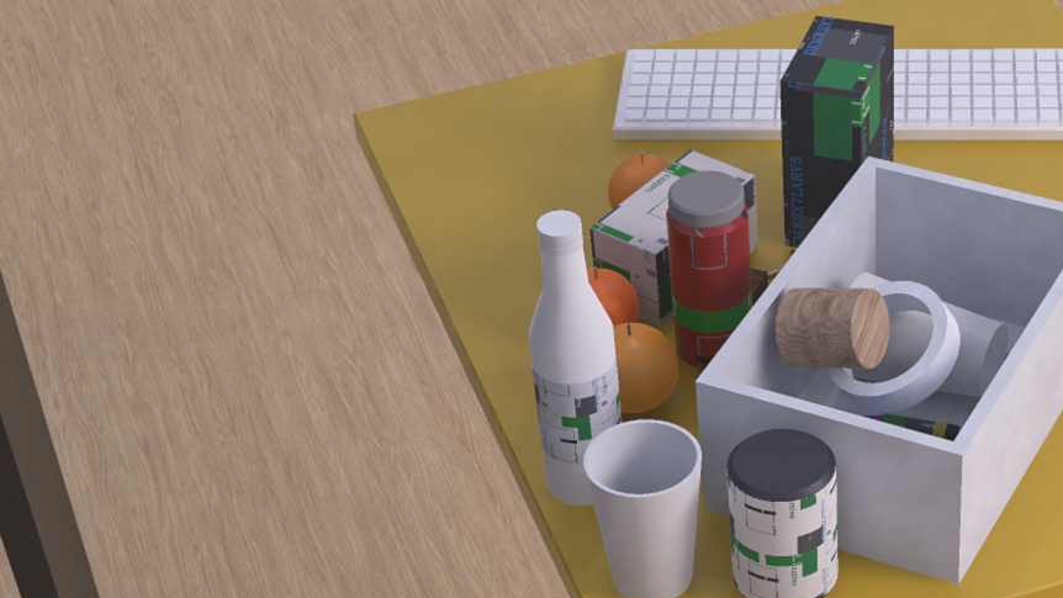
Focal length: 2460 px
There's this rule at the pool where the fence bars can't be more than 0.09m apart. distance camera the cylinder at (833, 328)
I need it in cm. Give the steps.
True size ≈ 8.1 cm
Endpoints: (776, 327), (888, 329)
Size in pixels = √((888 - 776)² + (329 - 327)²) = 112 px
Depth = focal length × true size / size in pixels = 2460 × 8.1 / 112 = 177.9 cm
